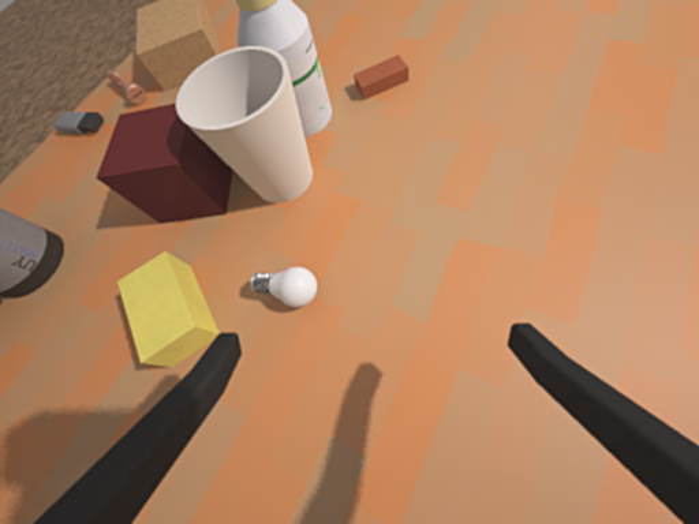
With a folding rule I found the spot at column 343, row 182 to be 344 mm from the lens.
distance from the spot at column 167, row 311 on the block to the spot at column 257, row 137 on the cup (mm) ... 170
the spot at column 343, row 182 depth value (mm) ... 344
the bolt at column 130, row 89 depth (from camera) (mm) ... 451
